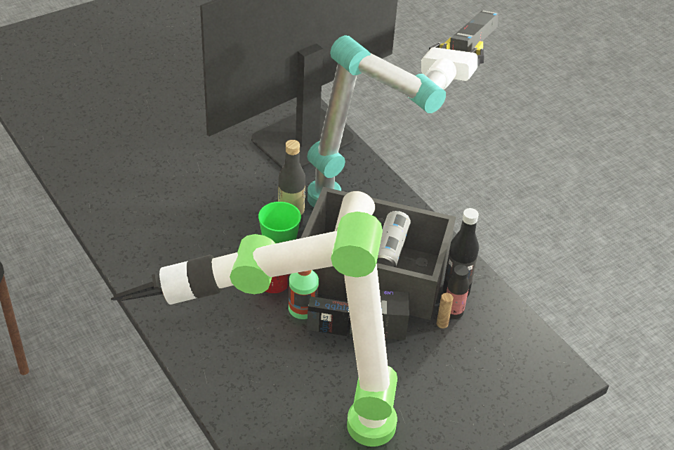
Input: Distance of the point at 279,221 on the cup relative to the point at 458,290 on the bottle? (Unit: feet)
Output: about 1.4 ft
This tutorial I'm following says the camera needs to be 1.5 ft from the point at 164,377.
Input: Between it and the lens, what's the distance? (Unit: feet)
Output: about 10.2 ft
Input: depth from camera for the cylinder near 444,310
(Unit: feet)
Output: about 7 ft
